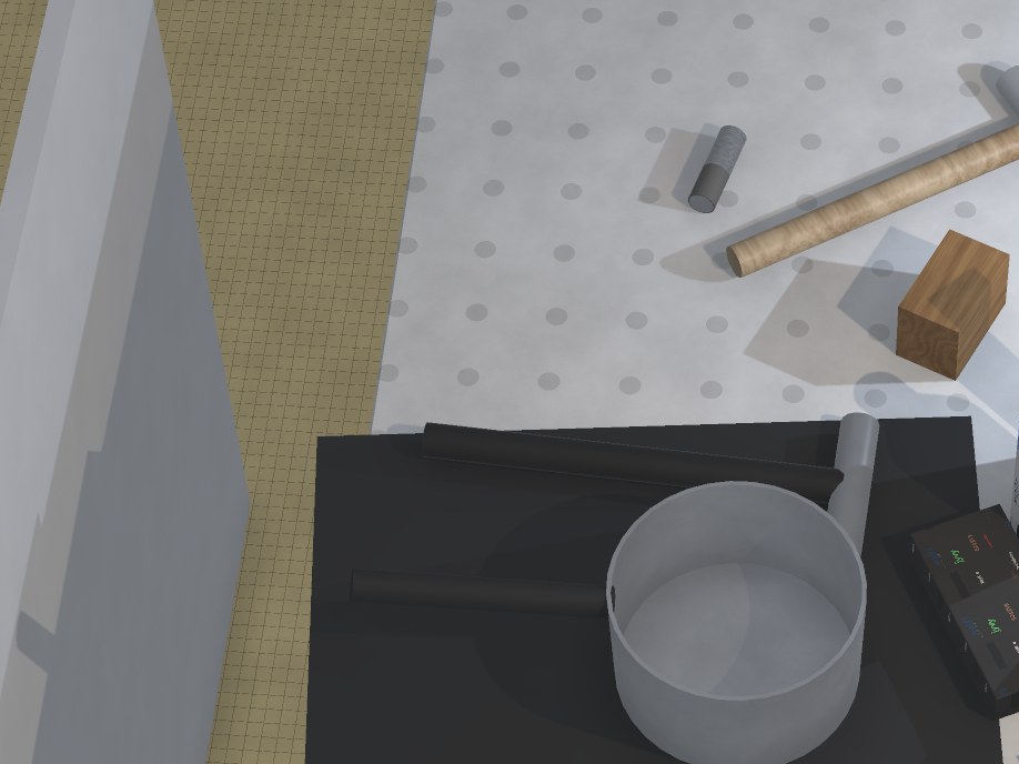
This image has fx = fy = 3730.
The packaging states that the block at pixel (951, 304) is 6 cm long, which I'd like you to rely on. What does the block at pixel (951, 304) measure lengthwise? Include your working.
Real size ≈ 6.0 cm, as given
Answer: 6.0 cm
